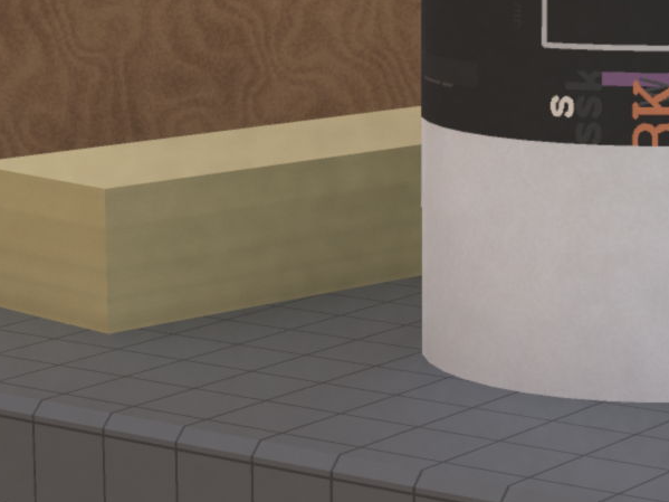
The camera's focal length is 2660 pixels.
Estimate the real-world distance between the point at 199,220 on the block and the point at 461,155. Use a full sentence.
In the real scene, the point at 199,220 on the block and the point at 461,155 are separated by 6.9cm, point to point.
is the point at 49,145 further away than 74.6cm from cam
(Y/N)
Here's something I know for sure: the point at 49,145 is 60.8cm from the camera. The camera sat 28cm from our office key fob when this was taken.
N
